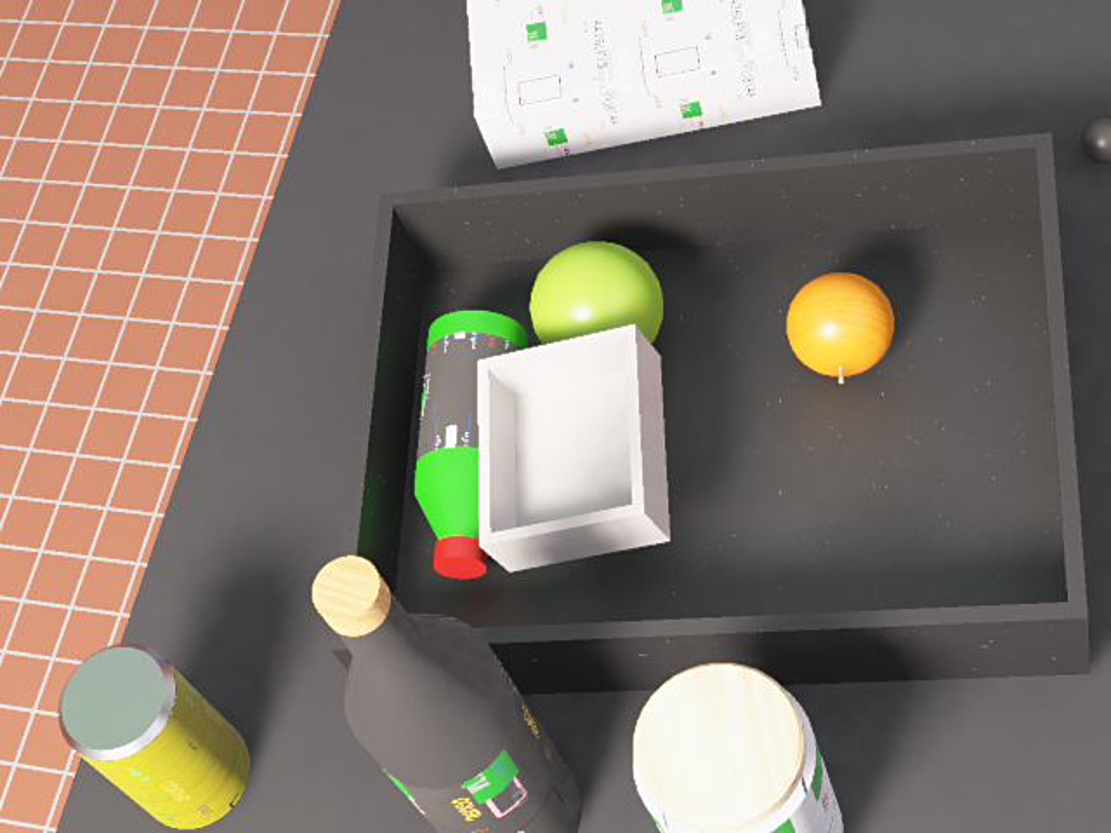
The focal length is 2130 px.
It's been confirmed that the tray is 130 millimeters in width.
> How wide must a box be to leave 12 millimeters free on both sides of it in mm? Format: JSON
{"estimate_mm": 154}
